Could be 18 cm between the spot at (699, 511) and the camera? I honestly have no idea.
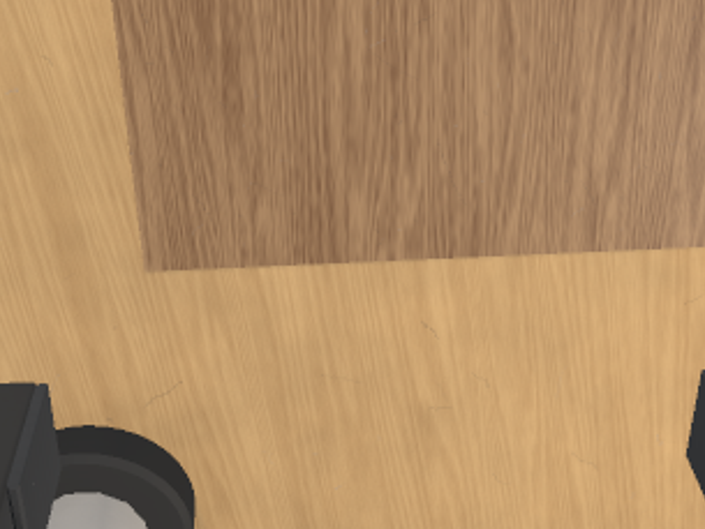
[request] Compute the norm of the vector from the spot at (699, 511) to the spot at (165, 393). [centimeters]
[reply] 25 cm
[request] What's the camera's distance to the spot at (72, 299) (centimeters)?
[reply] 46 cm
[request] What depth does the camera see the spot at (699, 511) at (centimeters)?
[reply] 54 cm
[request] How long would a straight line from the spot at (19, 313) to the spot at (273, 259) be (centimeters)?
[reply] 11 cm
